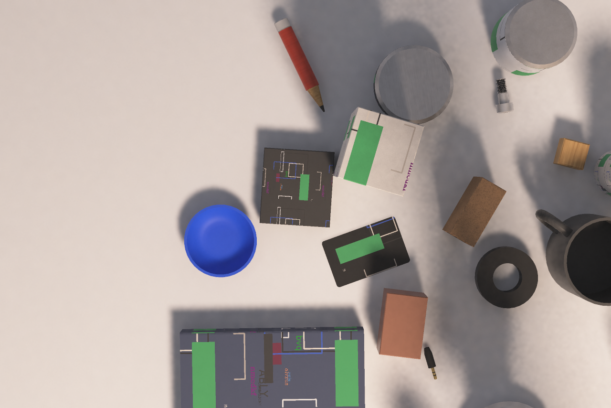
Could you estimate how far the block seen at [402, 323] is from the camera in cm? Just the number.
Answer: 138
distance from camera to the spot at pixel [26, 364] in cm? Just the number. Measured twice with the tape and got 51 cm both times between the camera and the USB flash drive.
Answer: 144
